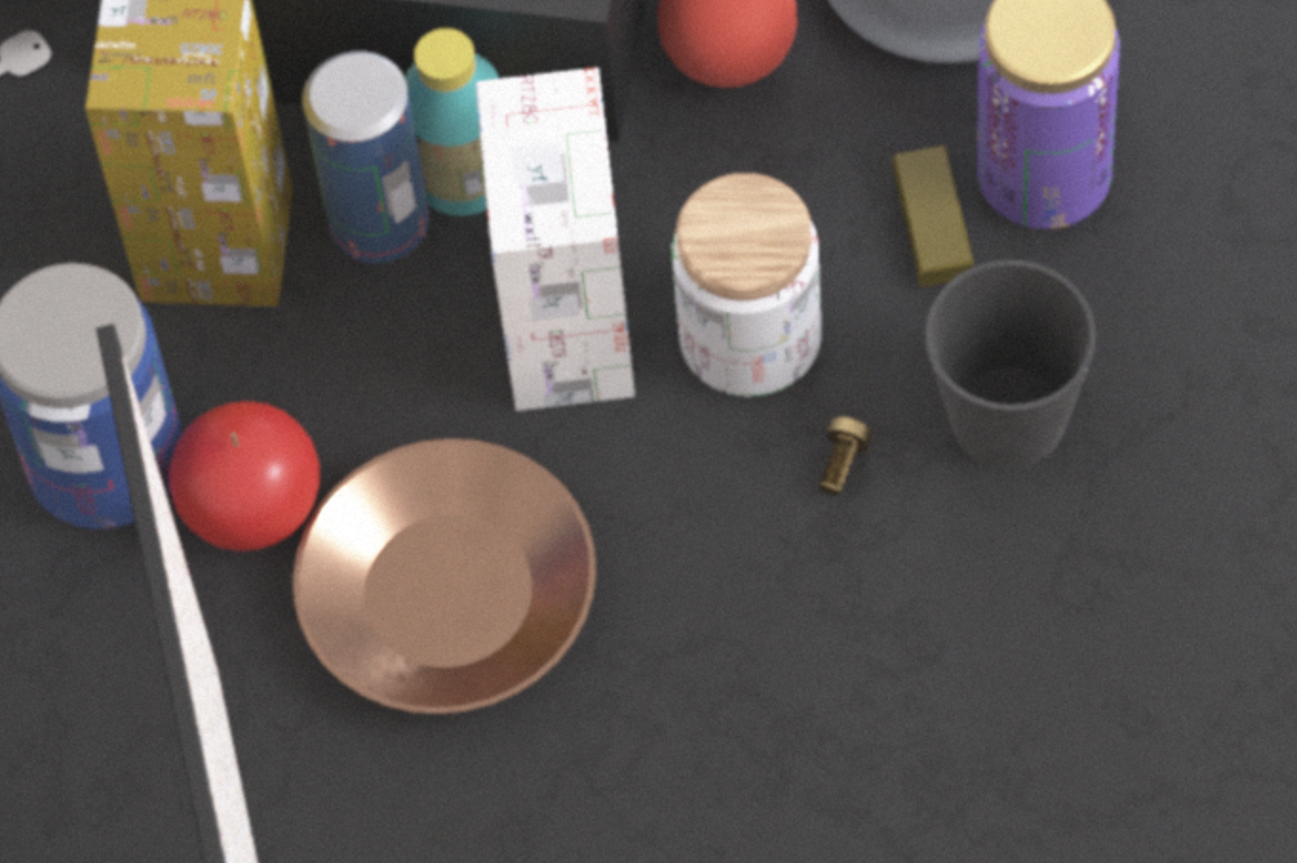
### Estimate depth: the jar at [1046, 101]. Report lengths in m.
2.42 m.

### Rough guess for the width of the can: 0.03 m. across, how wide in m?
0.05 m.

